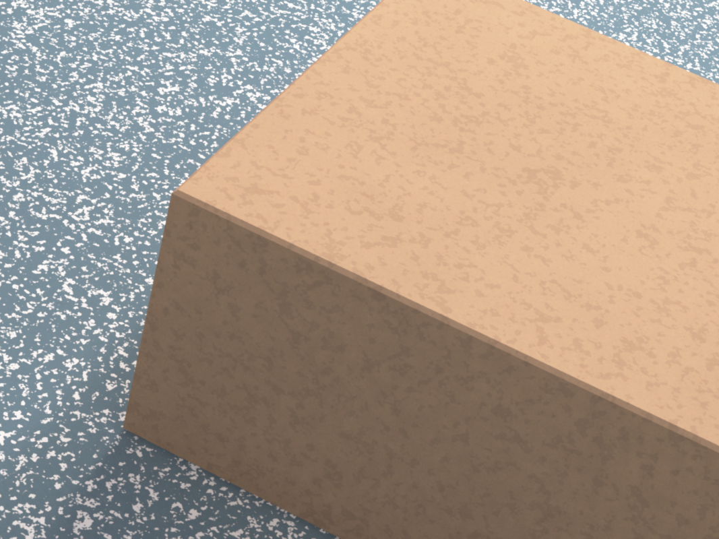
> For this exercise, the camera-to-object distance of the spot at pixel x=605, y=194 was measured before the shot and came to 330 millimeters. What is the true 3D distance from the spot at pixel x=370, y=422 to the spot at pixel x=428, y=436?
12 millimeters
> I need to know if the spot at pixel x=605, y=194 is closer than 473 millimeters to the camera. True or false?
True
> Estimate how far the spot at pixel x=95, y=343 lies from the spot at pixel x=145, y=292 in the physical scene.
22 millimeters
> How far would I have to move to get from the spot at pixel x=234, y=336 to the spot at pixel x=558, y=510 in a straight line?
69 millimeters
